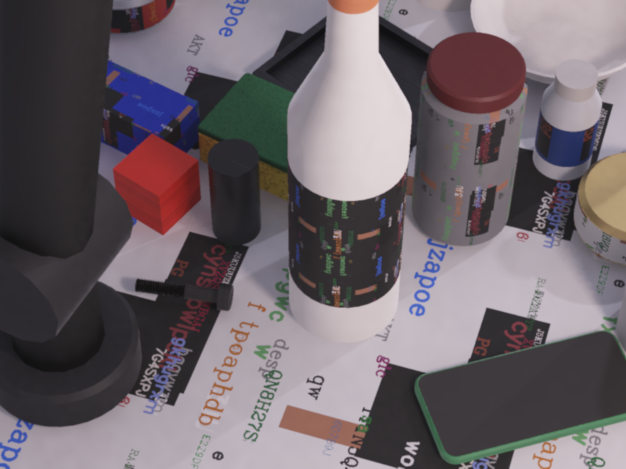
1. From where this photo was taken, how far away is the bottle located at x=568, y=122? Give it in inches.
It's about 46.1 in away.
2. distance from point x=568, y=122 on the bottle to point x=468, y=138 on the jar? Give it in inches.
Estimated: 4.7 in.
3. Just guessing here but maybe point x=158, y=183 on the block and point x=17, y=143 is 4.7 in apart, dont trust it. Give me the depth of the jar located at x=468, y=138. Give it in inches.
Maybe 42.7 in.
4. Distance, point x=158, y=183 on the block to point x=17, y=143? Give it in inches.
Around 11 in, point to point.
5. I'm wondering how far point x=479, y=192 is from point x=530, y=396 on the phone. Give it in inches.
roughly 5.7 in
